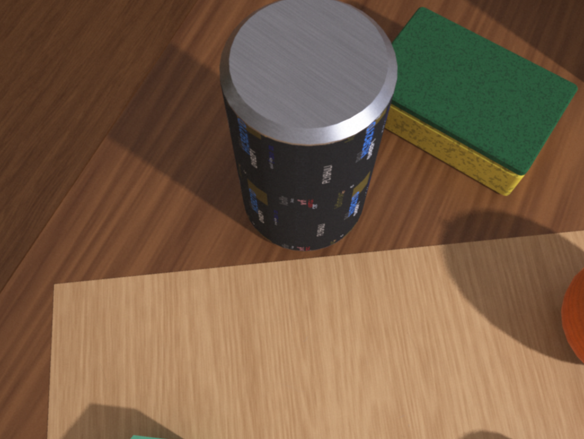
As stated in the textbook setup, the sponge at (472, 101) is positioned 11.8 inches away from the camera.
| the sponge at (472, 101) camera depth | 11.8 inches |
